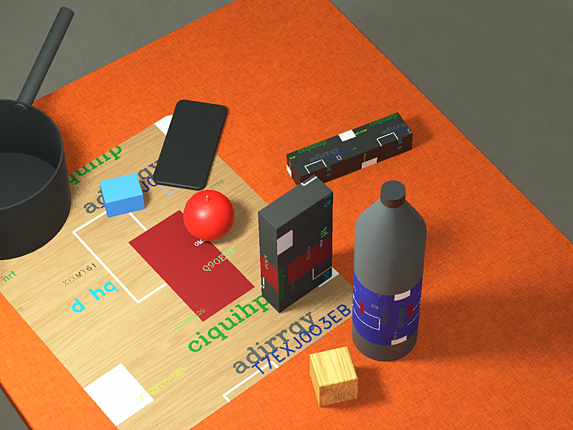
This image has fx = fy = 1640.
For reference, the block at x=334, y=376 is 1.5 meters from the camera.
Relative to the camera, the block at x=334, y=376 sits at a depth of 1.5 meters.
